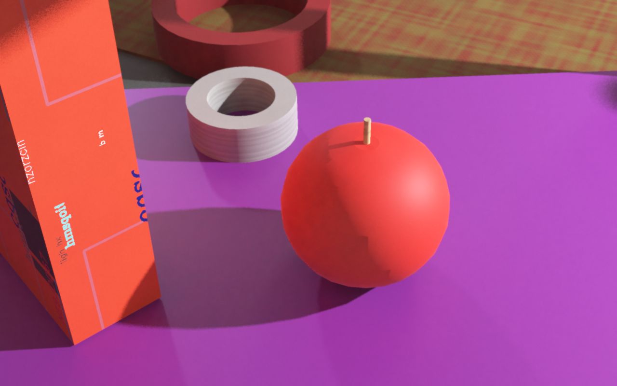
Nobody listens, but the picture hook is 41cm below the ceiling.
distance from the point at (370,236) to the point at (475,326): 6cm.
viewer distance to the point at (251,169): 41cm.
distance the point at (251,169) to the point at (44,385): 14cm.
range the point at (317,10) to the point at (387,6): 7cm.
